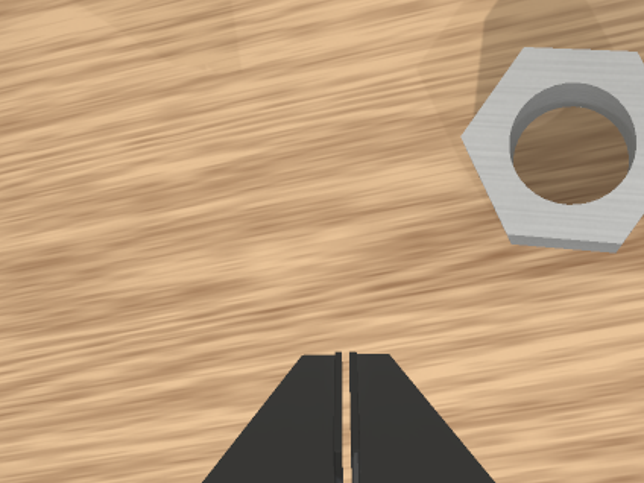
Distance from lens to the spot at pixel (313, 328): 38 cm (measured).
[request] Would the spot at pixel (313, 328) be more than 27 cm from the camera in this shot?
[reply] yes
